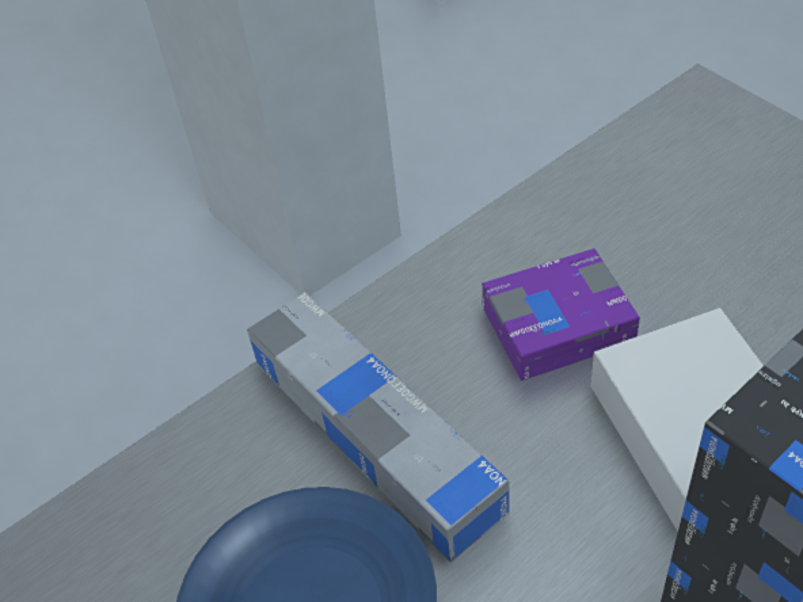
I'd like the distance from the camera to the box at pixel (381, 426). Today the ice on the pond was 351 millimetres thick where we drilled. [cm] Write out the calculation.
True span ~ 5.5 cm
Endpoints: (344, 453), (409, 389)
Apparent span = sqrt((409 - 344)**2 + (453 - 389)**2) = 91 px
Focal length ~ 1040 px
Distance = focal length * true span / apparent span = 1040 * 5.5 / 91 = 62.9 cm
